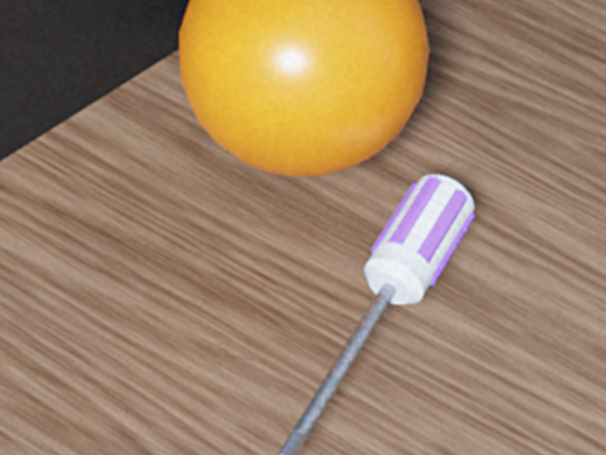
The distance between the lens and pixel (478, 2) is 72.7 cm.
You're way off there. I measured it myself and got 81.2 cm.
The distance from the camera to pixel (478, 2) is 81.2 cm.
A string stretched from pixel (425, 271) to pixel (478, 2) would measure 15.1 cm.
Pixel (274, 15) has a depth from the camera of 69.4 cm.
